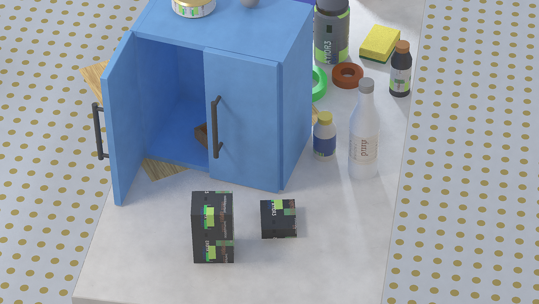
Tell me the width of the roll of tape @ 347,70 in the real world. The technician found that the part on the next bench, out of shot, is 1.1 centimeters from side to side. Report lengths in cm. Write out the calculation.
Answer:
Distance from the camera ≈ 312.1 cm
Endpoints: (332, 75), (363, 75)
Size in the image = 363 − 332 = 31 px
Focal length ≈ 1440 px
Real size = distance from the camera × size in the image / focal length = 312.1 × 31 / 1440 = 6.7 cm
